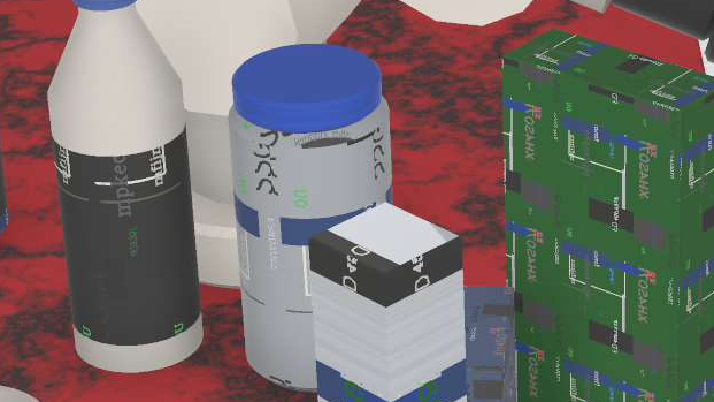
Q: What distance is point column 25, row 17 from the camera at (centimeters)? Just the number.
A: 165.2
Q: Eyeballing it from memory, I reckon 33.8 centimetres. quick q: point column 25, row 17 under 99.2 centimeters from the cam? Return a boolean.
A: false
